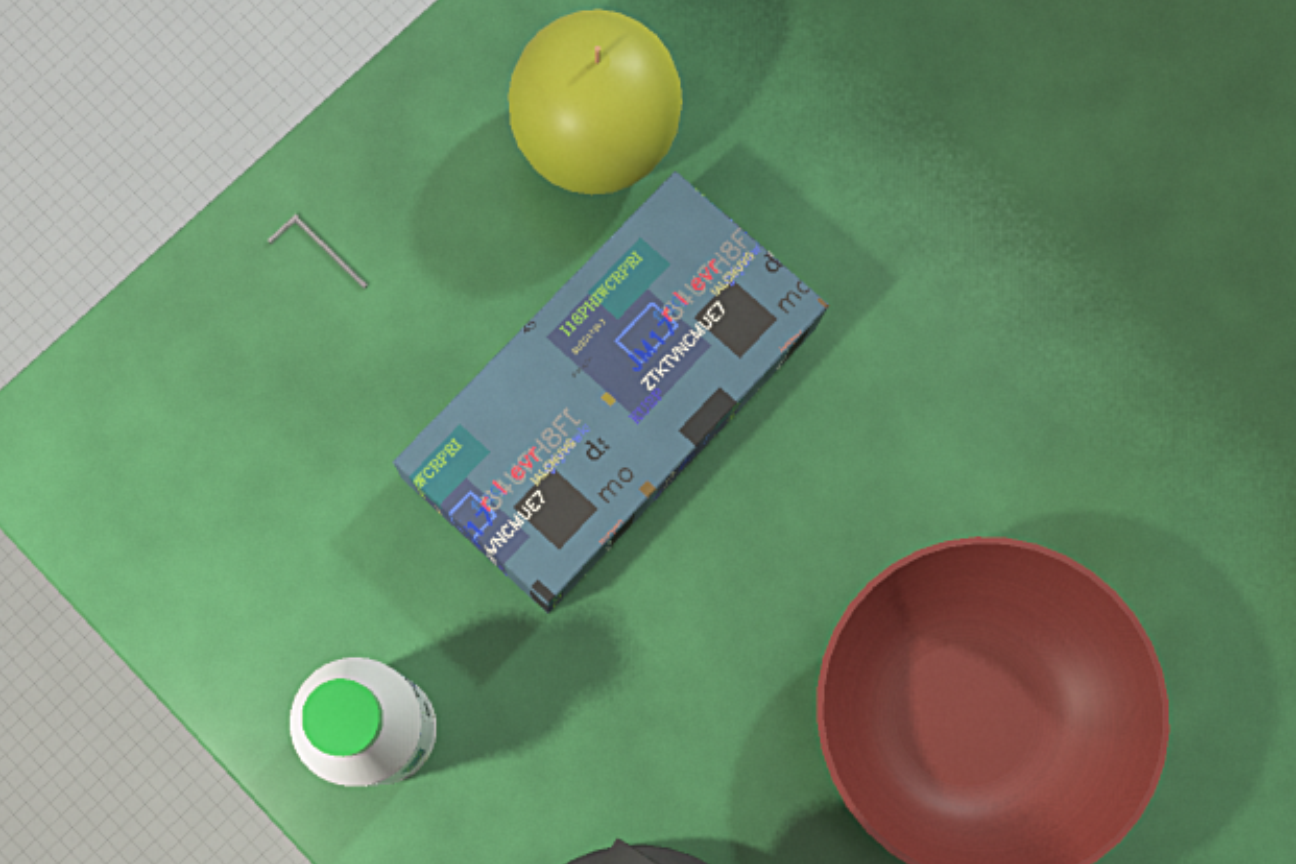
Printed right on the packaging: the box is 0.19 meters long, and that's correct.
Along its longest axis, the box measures 0.19 meters.
